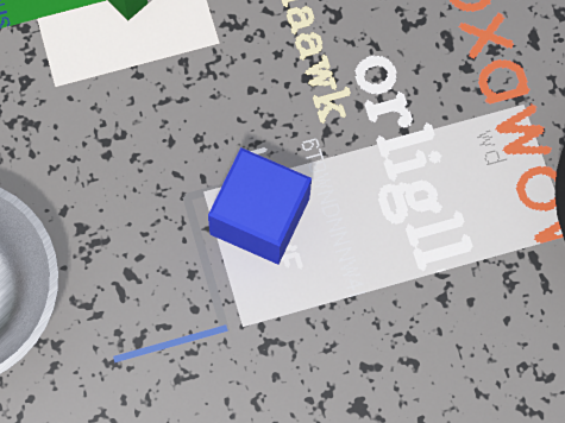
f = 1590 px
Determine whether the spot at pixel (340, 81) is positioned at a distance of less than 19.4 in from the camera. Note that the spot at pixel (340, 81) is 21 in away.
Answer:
No.
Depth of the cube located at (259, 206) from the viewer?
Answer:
19.5 in.
